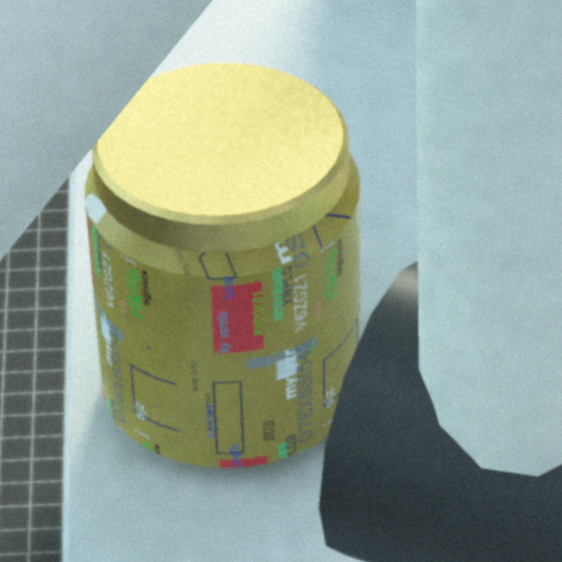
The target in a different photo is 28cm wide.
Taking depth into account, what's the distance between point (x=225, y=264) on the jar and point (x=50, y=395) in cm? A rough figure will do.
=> Looks like 116cm.
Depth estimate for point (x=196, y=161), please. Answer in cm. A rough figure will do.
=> Maybe 87cm.
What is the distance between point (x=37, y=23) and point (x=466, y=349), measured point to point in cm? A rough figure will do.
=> I'd say 27cm.
